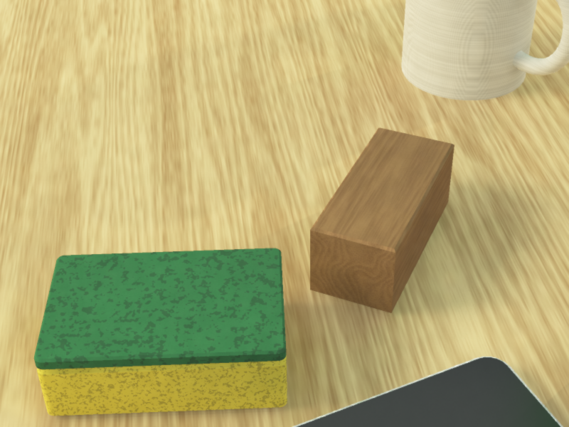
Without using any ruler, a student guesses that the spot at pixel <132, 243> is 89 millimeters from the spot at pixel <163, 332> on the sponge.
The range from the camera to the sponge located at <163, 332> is 384 millimeters.
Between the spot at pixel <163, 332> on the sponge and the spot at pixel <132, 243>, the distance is 107 millimeters.
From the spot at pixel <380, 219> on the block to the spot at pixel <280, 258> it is 50 millimeters.
